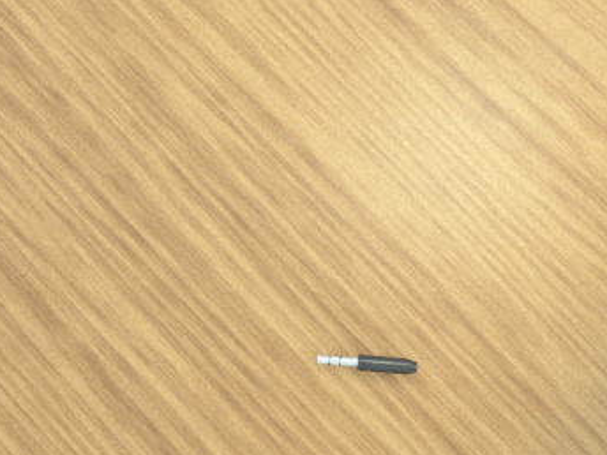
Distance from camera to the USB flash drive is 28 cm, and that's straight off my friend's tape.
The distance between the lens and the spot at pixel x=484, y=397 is 39.5 cm.
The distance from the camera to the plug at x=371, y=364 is 39.2 cm.
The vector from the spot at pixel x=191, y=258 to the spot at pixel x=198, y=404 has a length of 10.6 cm.
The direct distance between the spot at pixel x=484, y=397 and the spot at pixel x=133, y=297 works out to 26.4 cm.
